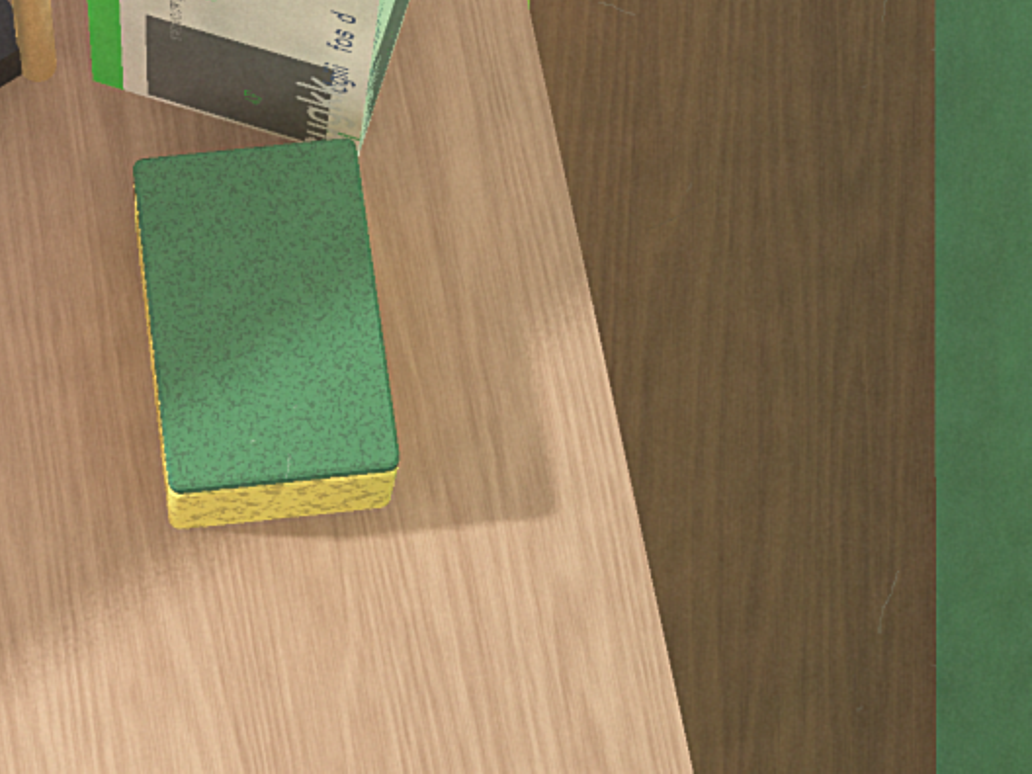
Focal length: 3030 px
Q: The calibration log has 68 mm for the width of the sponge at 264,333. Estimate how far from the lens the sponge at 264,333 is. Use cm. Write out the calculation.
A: Actual size = 6.8 cm (given)
Edge pixels: (149, 345), (380, 319)
Size in the image = sqrt((380 - 149)^2 + (345 - 319)^2) = 232 px
Depth = focal length * actual size / size in the image = 3030 * 6.8 / 232 = 88.8 cm
